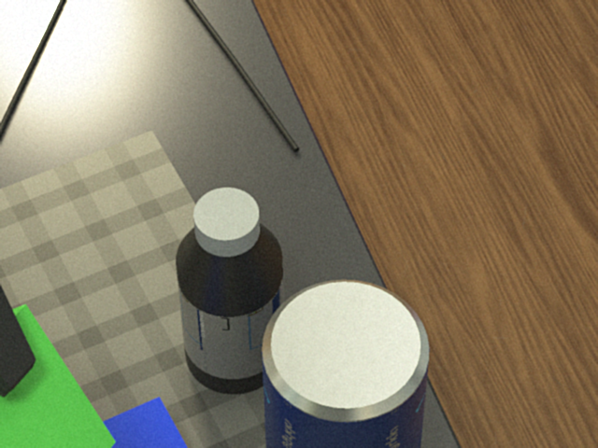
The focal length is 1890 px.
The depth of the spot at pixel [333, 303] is 84.6 cm.
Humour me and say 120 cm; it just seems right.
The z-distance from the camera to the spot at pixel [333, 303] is 84.6 cm.
